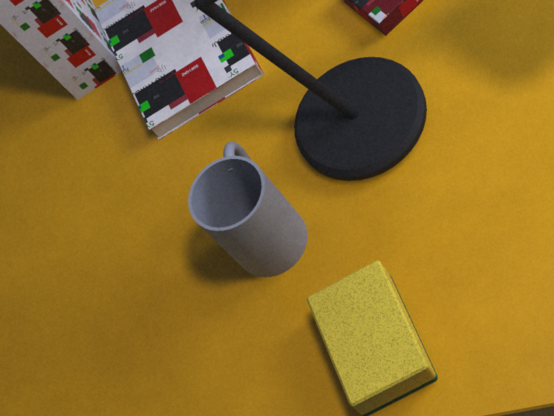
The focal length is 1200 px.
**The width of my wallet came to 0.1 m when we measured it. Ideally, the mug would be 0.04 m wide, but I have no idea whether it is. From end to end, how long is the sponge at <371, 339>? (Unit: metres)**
0.12 m.

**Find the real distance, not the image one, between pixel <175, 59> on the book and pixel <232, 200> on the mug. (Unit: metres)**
0.21 m.

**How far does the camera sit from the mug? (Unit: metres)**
1.09 m.

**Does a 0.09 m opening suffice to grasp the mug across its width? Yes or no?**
Yes.

